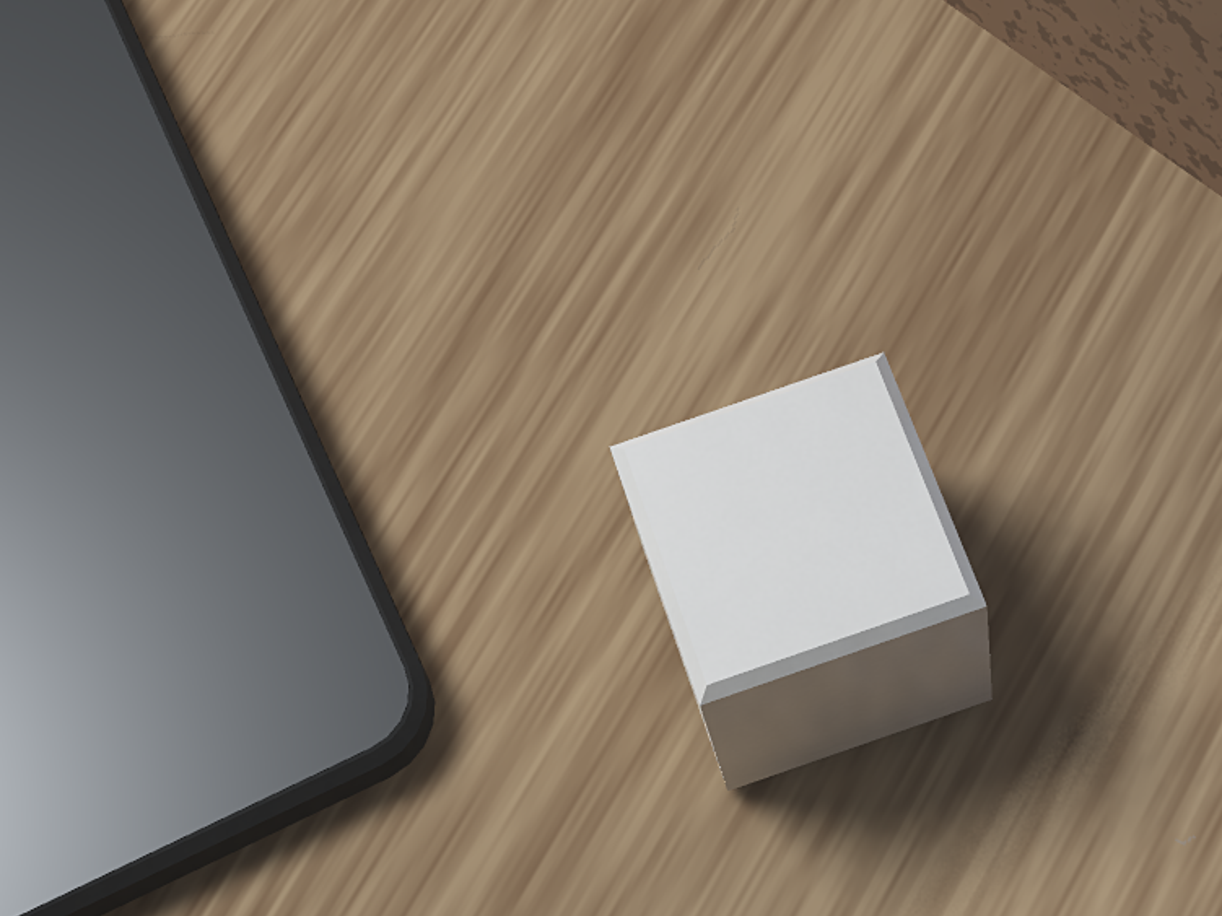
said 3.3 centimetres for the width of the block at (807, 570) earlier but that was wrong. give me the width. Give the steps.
Depth ~ 33.1 cm
Edge pixels: (667, 619), (950, 521)
Apparent size = sqrt((950 - 667)**2 + (619 - 521)**2) = 299 px
Focal length ~ 2900 px
Real size = depth * apparent size / focal length = 33.1 * 299 / 2900 = 3.4 cm
